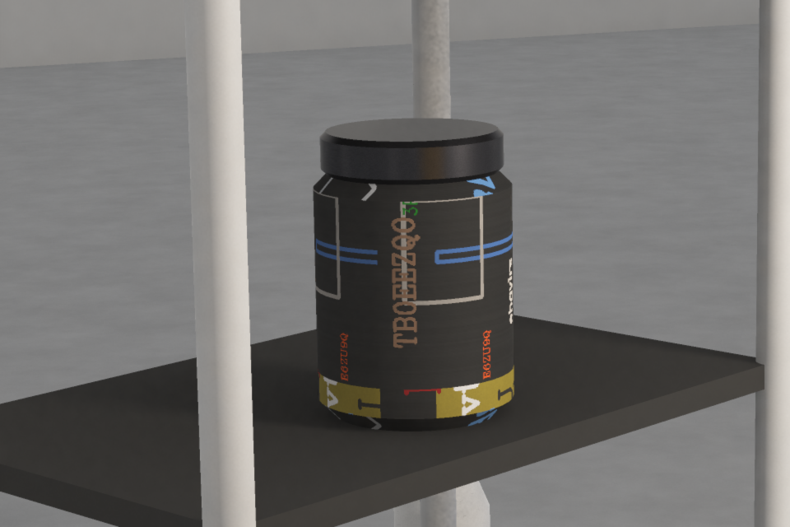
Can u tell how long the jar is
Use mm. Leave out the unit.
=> 115
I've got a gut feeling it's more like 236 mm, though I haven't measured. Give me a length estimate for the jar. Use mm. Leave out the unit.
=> 115
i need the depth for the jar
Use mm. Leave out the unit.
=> 829
